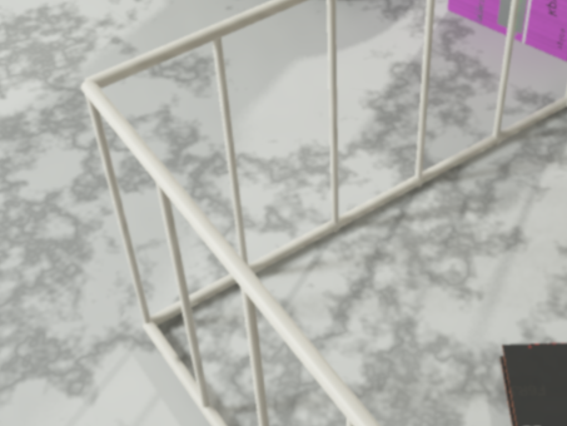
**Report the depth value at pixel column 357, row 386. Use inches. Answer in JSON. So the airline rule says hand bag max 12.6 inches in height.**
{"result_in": 15.7}

